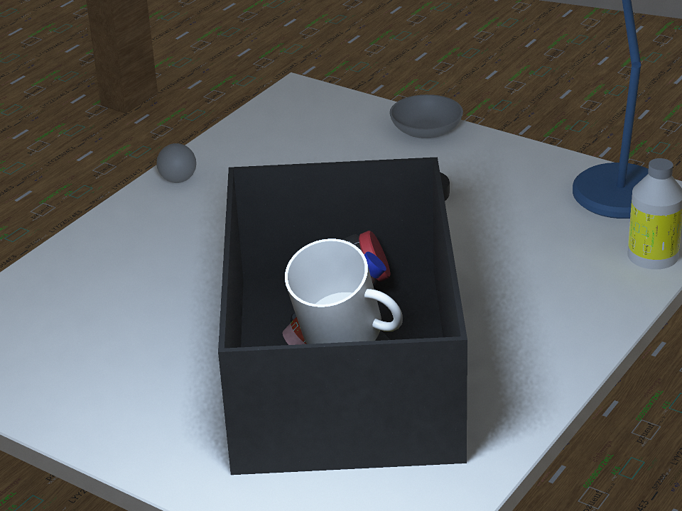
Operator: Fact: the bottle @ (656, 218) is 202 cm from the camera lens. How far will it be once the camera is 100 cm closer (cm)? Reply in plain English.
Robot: It works out to 102 cm.
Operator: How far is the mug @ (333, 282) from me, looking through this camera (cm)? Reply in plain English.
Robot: 177 cm.
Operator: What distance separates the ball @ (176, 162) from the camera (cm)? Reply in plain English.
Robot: It's 226 cm away.
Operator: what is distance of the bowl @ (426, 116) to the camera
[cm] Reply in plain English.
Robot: The camera is 242 cm from the bowl @ (426, 116).
